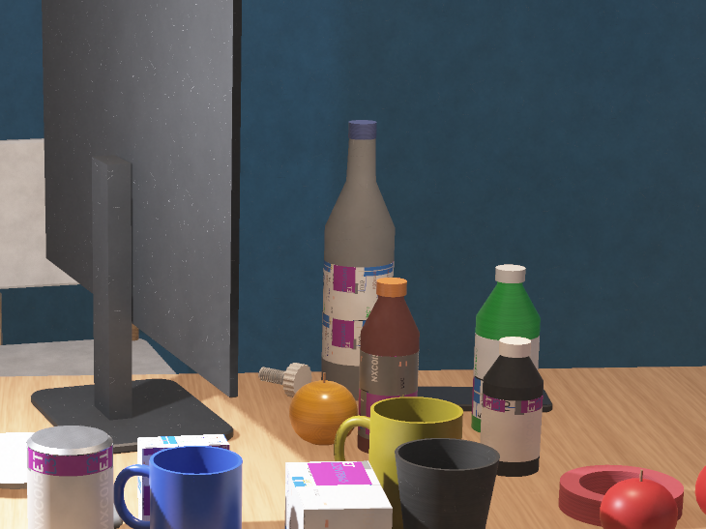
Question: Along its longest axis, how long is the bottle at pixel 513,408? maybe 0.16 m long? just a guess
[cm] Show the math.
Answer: Distance ≈ 187.3 cm
Edge pixels: (508, 476), (515, 337)
Size in pixels = √((515 - 508)² + (476 - 337)²) = 139 px
Focal length ≈ 1950 px
Real size = distance · size in pixels / focal length = 187.3 · 139 / 1950 = 13.4 cm
